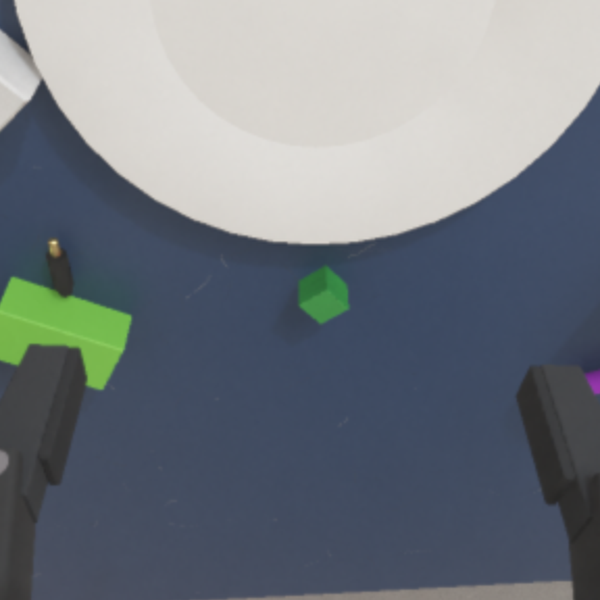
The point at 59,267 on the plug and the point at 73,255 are 0.5 in apart.
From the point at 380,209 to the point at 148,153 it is 4.5 in.
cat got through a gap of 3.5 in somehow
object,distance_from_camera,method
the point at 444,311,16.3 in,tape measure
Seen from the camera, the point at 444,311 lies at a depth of 16.3 in.
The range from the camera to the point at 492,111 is 12 in.
